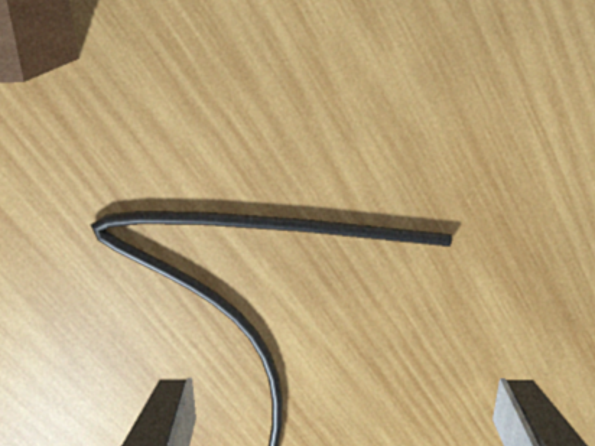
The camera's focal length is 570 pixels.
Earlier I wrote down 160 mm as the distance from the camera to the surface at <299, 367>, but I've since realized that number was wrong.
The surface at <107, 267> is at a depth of 224 mm.
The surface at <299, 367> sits 246 mm from the camera.
